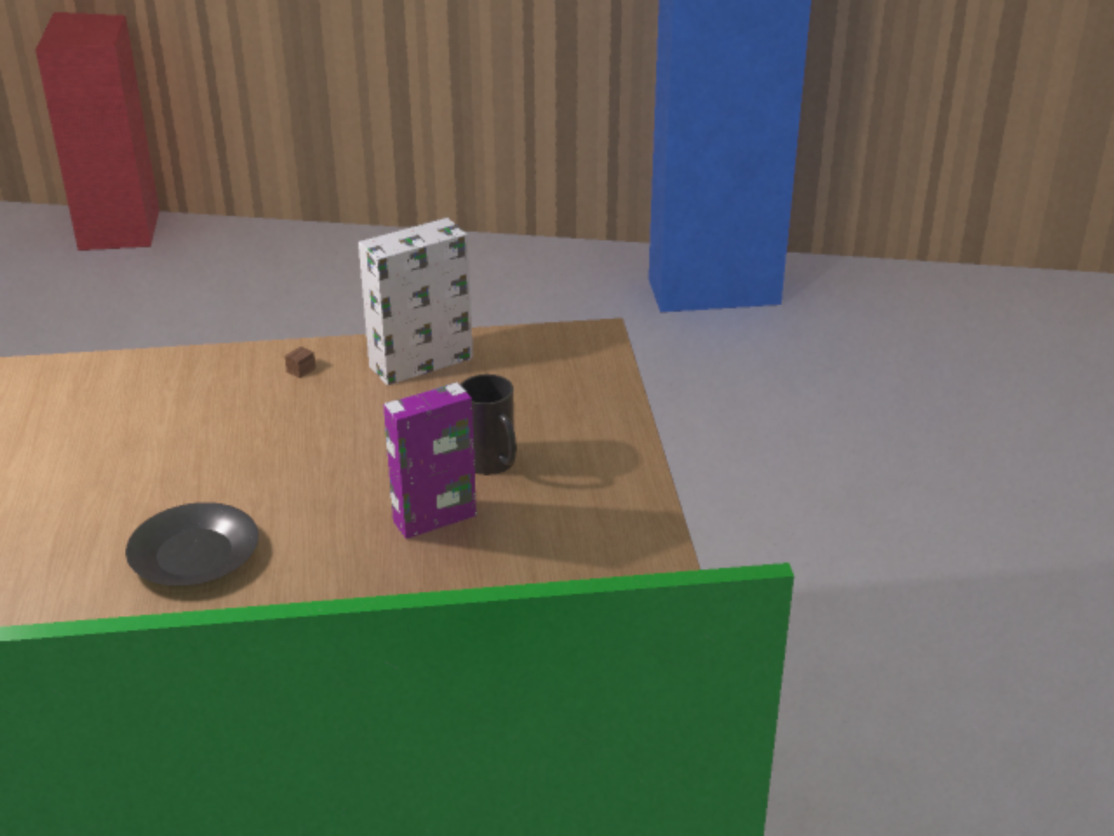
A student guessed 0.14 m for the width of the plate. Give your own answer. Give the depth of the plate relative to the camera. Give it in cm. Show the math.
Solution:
True size ≈ 15.9 cm
Edge pixels: (128, 559), (256, 527)
Size in the image = √((256 - 128)² + (559 - 527)²) = 132 px
Focal length ≈ 1460 px
Distance = focal length × true size / size in the image = 1460 × 15.9 / 132 = 175.9 cm
